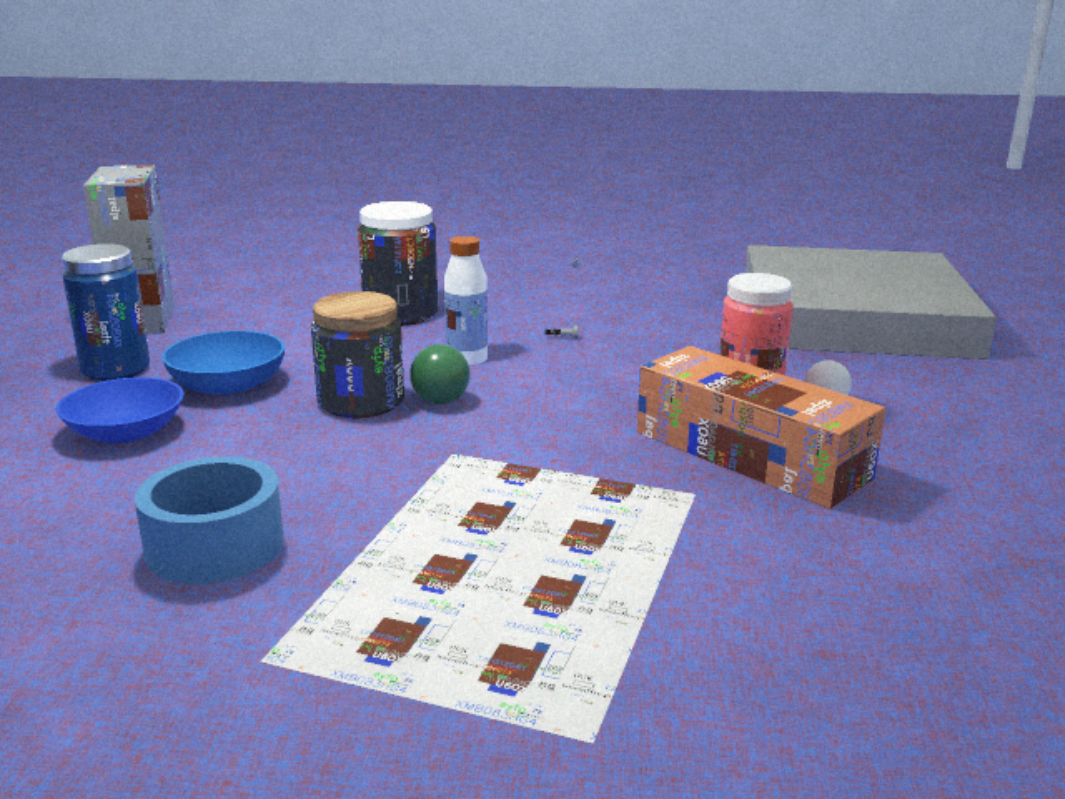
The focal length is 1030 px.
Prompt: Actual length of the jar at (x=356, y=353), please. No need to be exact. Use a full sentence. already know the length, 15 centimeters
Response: The span of the jar at (x=356, y=353) along its longest direction is 15 centimeters.

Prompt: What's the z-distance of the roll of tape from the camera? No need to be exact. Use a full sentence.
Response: The range from the camera to the roll of tape is 89 centimeters.

